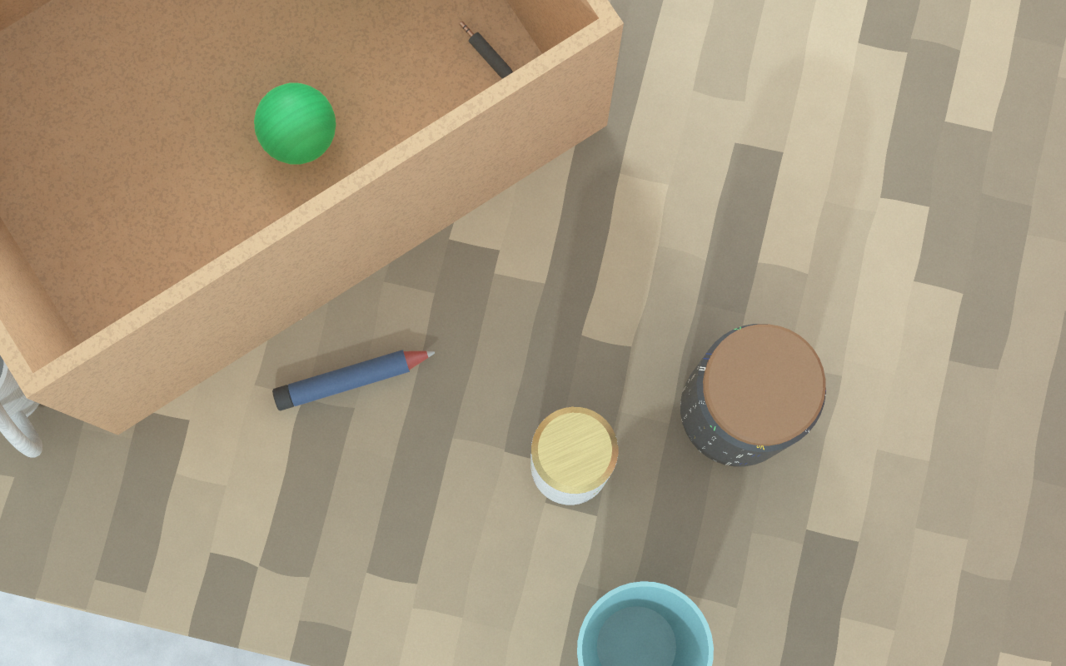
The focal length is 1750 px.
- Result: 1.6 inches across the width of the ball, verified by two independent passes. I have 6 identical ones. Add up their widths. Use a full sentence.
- That would be 9.6 inches.
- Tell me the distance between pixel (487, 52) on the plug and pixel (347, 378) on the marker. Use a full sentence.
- In the real scene, pixel (487, 52) on the plug and pixel (347, 378) on the marker are separated by 7.3 inches, point to point.
